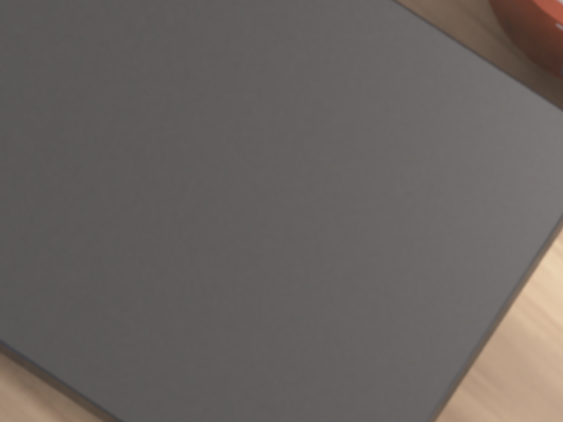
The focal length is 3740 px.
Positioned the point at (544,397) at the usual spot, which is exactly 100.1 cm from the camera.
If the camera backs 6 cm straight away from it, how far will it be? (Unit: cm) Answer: 106.1
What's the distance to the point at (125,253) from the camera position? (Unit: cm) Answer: 94.2
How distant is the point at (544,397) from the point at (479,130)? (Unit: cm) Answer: 9.3
